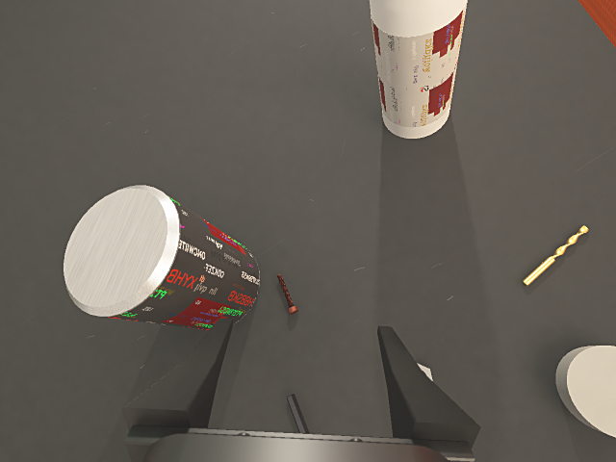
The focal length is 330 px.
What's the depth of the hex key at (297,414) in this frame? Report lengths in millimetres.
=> Around 220 mm
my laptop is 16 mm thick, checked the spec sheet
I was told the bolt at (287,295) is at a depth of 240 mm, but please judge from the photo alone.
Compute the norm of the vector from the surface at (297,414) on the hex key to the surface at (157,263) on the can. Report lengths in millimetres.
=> Around 137 mm
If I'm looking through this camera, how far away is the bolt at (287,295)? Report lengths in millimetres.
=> Around 250 mm
